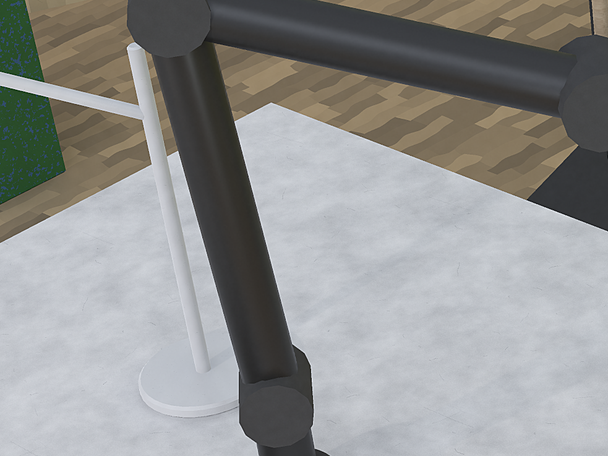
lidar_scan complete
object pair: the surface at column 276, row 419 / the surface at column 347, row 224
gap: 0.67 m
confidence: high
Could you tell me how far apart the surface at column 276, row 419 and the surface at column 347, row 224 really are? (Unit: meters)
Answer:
0.67
